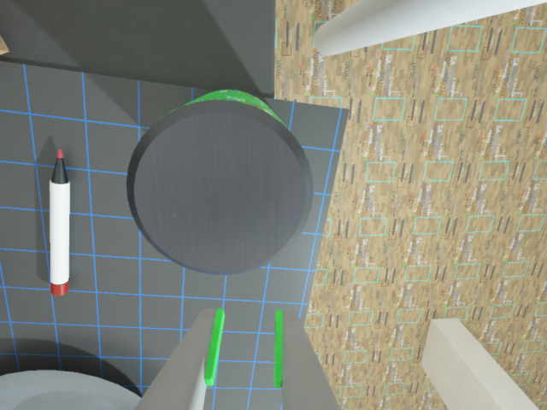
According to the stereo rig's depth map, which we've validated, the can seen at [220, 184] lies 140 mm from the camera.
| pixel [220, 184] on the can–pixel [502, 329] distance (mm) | 2049 |
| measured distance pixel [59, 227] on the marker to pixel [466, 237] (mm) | 1579 |
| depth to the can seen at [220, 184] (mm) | 140 |
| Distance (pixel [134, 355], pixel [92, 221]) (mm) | 145 |
